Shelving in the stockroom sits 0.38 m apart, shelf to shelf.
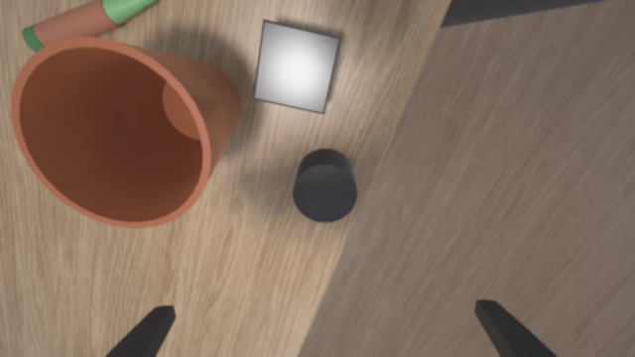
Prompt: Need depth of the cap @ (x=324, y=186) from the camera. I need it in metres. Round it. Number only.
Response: 0.19

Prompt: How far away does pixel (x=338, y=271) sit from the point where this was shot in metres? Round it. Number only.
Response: 1.23

